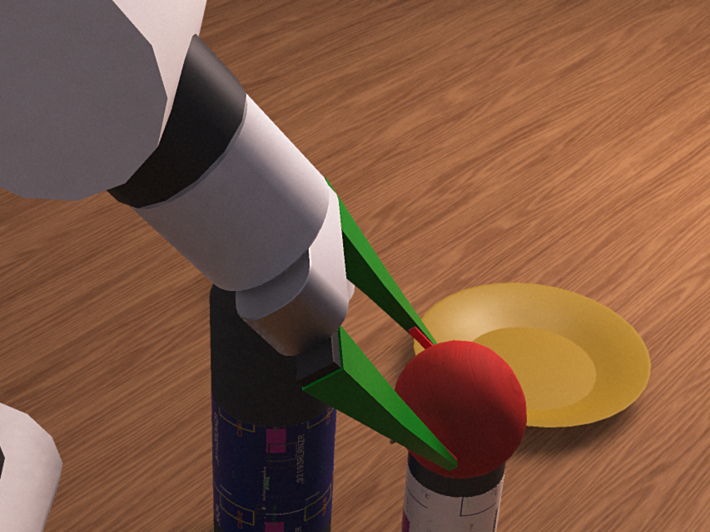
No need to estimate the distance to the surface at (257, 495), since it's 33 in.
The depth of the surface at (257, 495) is 33 in.
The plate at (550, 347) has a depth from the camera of 43.5 in.
